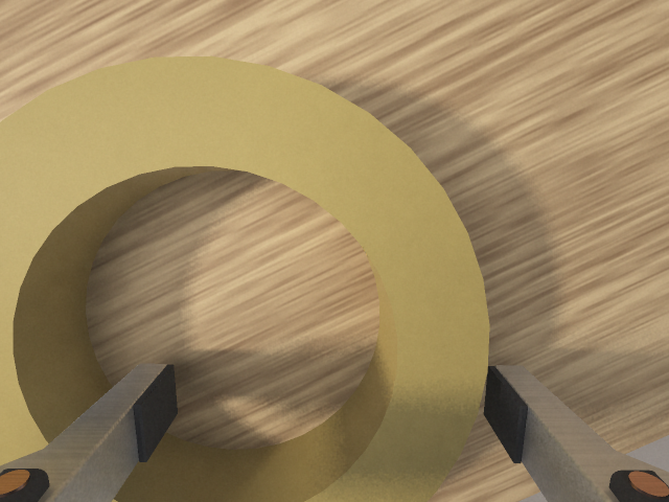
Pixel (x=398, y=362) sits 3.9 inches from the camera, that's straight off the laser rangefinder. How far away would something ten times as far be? 39 inches.
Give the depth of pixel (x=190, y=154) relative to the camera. 3.5 inches.
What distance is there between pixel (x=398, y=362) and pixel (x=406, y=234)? 1.3 inches.
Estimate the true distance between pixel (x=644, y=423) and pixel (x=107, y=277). 7.5 inches.
